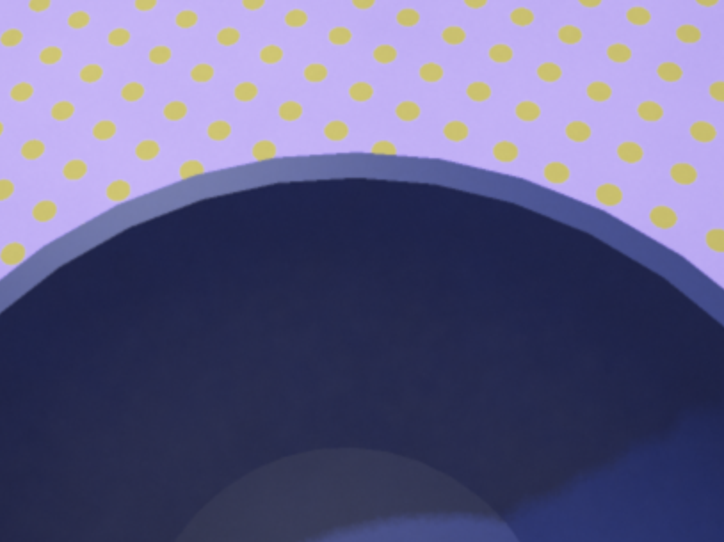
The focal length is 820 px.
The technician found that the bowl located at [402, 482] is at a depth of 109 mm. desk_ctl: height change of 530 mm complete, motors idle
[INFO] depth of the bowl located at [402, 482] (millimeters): 109
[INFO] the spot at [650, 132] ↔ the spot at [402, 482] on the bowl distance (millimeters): 72
